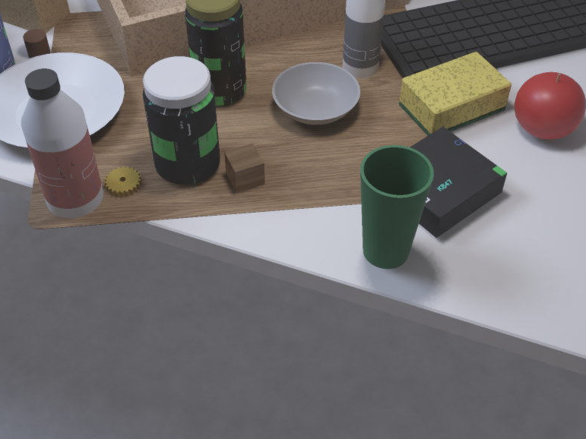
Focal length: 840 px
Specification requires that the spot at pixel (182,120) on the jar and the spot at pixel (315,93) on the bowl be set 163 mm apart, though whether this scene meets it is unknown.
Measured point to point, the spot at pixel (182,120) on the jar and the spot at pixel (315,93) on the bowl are 222 mm apart.
